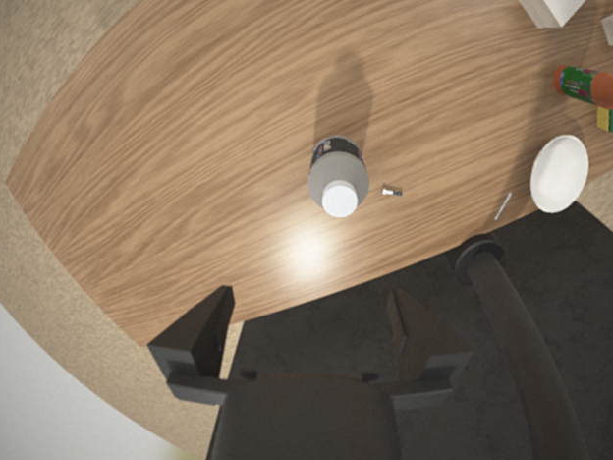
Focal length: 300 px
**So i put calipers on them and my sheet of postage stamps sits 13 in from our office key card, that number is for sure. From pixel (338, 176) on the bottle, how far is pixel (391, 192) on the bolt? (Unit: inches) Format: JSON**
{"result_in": 5.3}

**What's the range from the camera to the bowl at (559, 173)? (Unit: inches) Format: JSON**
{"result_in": 12.9}

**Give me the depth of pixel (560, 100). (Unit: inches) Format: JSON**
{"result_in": 11}

